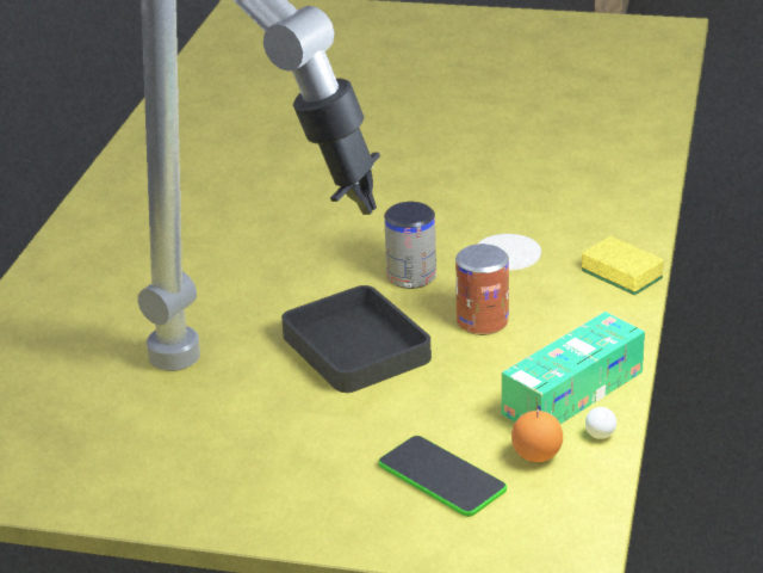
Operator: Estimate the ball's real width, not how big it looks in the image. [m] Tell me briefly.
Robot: Measured across, the ball comes to 0.04 meters.
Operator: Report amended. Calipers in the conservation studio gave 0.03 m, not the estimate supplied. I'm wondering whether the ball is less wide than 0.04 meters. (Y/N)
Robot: Y.
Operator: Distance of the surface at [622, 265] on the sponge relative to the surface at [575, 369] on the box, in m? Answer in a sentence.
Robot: The segment joining the surface at [575, 369] on the box and the surface at [622, 265] on the sponge has a length of 0.26 meters.
